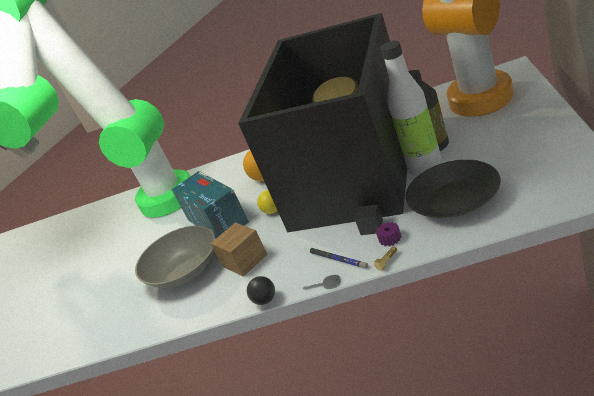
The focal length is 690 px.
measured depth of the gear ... 40.6 in
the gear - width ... 1.4 in
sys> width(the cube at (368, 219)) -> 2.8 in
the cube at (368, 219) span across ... 2.8 in
